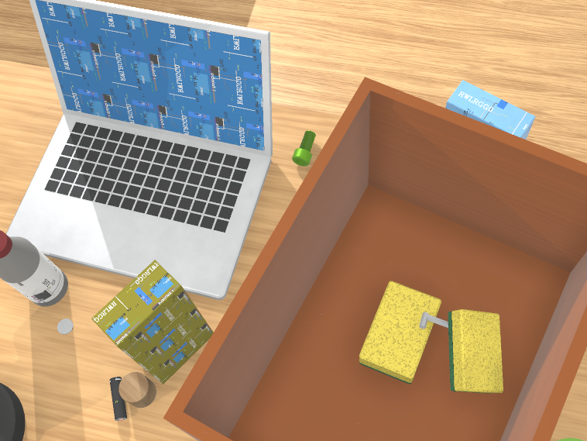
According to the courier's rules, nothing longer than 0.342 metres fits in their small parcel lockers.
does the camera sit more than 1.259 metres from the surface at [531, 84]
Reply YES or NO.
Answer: YES.
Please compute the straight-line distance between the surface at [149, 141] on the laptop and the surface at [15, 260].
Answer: About 0.266 metres.
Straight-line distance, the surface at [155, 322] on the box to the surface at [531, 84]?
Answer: About 1.378 metres.
